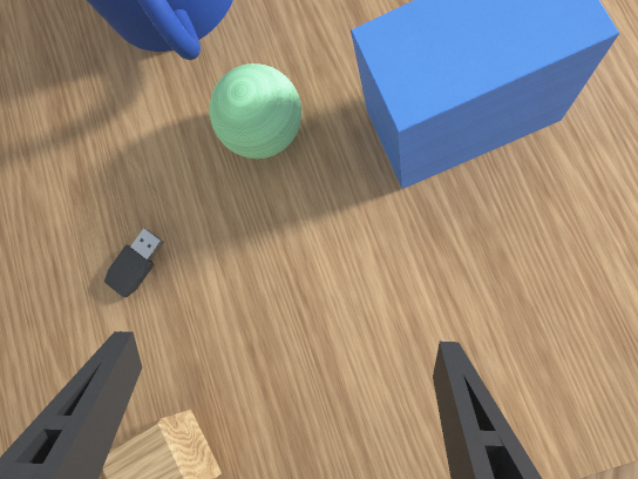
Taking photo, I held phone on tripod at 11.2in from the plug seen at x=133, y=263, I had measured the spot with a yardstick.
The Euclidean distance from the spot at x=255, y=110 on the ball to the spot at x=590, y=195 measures 6.8in.
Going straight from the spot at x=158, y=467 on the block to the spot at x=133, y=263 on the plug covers 4.4in.
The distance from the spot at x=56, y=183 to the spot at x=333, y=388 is 8.3in.
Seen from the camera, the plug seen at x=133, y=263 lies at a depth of 11.2in.
